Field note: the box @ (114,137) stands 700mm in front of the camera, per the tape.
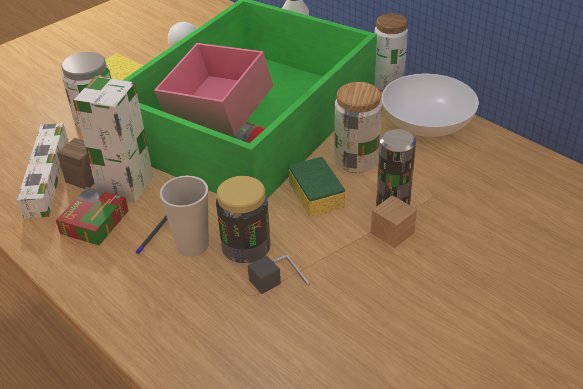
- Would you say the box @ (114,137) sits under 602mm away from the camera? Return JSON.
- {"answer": false}
